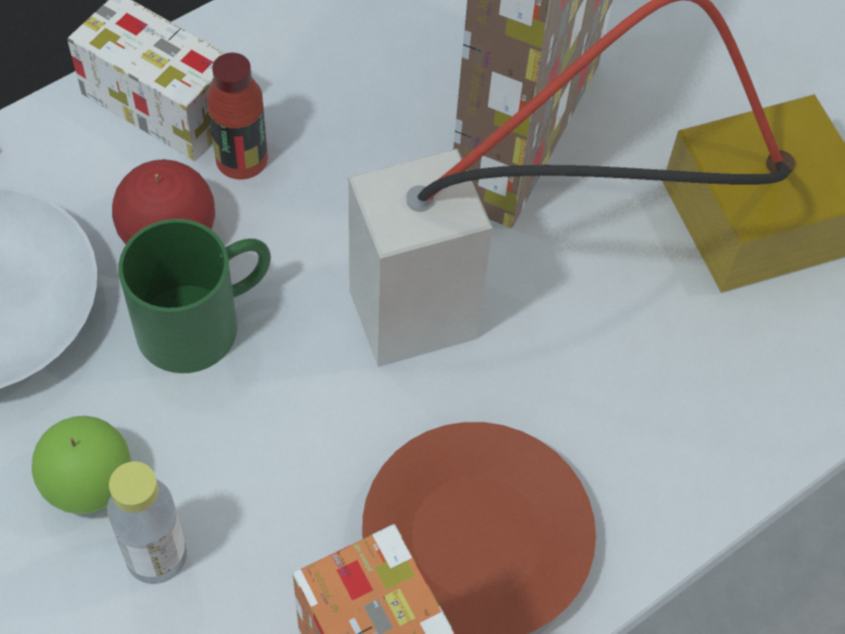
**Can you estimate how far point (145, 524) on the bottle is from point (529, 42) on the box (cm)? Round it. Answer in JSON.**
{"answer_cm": 41}

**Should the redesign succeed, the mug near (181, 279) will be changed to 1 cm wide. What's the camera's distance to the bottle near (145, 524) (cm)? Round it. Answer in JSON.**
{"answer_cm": 94}

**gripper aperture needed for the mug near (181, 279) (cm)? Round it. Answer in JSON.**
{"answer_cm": 9}

